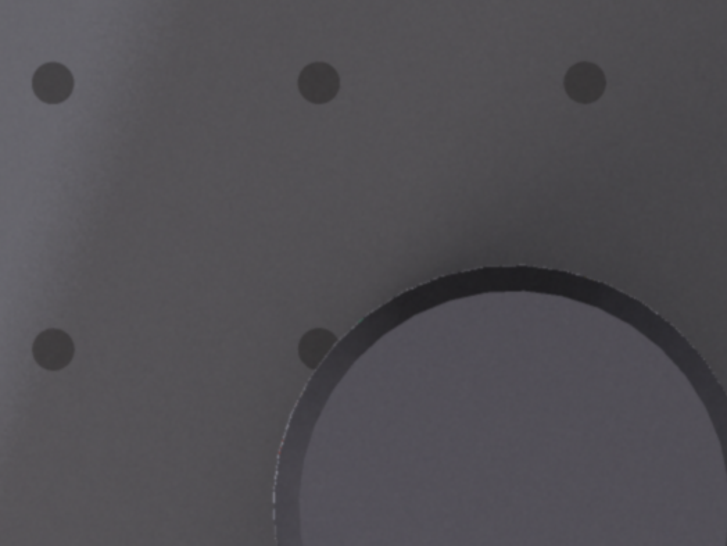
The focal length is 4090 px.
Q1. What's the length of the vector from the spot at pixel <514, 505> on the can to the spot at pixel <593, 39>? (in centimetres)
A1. 13.6 cm

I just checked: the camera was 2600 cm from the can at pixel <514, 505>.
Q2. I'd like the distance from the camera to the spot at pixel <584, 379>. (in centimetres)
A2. 62.5 cm

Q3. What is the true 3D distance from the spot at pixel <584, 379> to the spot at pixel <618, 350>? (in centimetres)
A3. 0.7 cm

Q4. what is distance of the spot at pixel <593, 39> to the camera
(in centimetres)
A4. 73.6 cm

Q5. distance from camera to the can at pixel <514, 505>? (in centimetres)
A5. About 62.5 cm, going by the photo. Is 2600 cm a typo?

